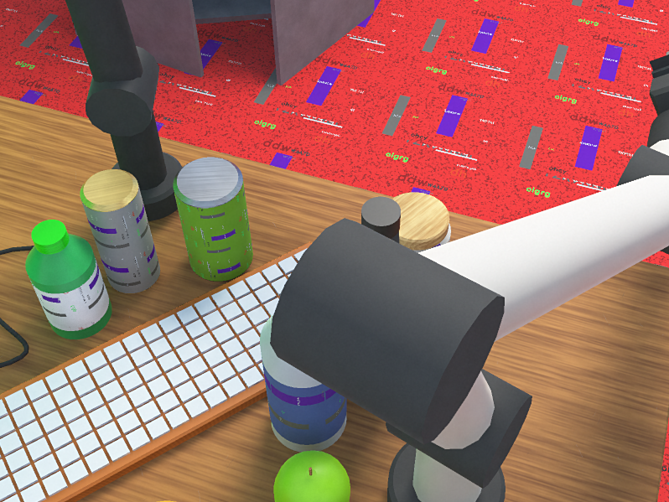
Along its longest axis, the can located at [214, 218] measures 131 millimetres.
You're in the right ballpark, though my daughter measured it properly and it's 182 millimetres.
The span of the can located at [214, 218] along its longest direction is 182 millimetres.
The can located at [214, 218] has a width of 88 millimetres.
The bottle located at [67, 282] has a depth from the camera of 1126 millimetres.
